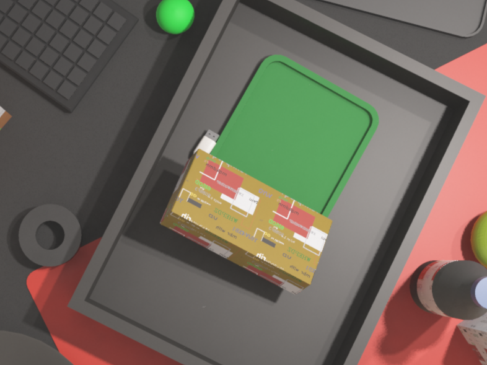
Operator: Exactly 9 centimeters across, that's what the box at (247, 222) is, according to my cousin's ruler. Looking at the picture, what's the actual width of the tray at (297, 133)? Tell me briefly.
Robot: 14.9 centimeters
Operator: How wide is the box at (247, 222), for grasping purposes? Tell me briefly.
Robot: 9 centimeters wide.
